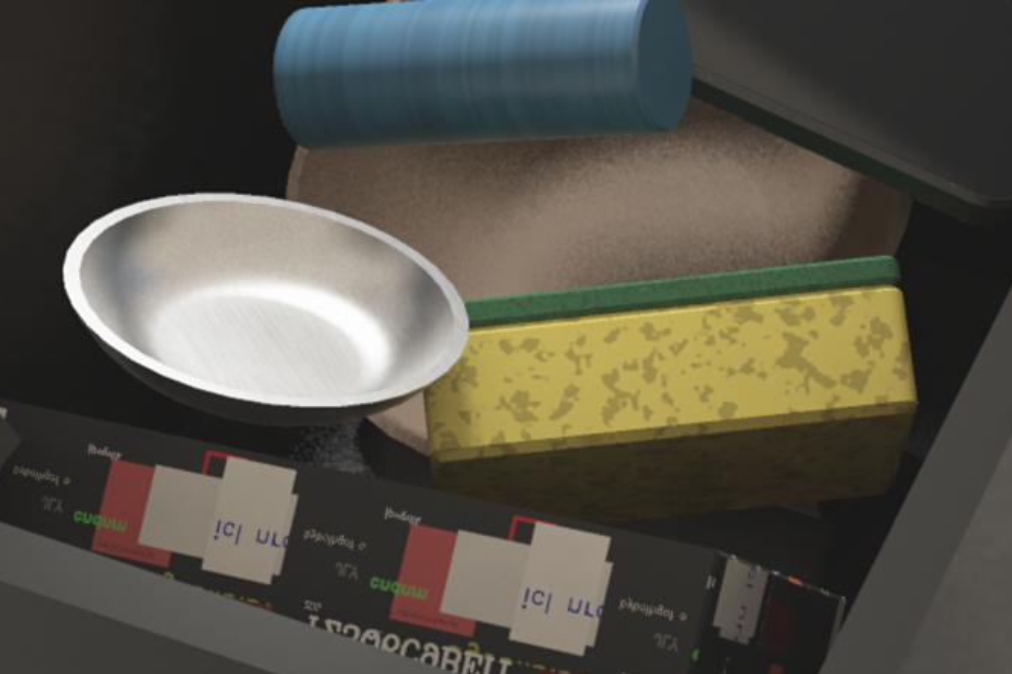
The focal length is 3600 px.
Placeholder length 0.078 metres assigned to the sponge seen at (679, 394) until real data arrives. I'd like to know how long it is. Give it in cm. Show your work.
Depth ≈ 74.7 cm
Edges: (427, 423), (911, 371)
Apparent span = √((911 - 427)² + (423 - 371)²) = 487 px
Physical span = depth × apparent span / focal length = 74.7 × 487 / 3600 = 10.1 cm
